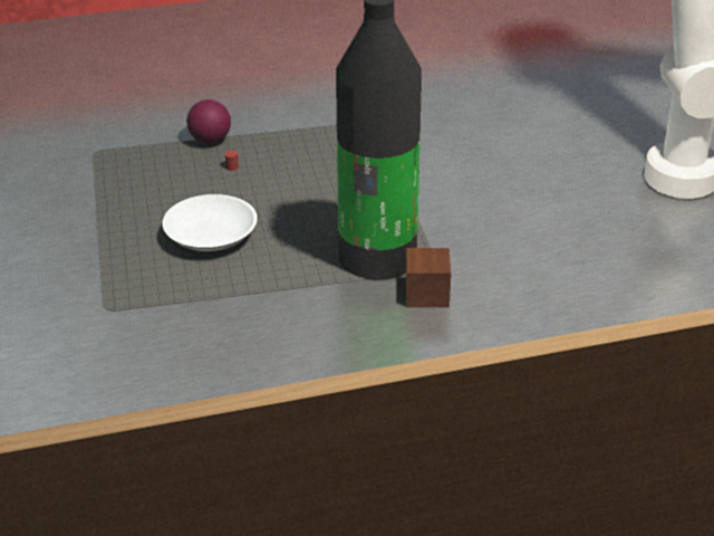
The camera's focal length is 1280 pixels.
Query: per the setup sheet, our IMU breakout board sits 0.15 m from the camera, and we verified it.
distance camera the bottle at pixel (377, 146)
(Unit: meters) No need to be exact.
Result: 1.3 m
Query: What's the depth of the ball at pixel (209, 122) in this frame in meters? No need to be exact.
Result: 1.6 m
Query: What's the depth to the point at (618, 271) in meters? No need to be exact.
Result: 1.4 m
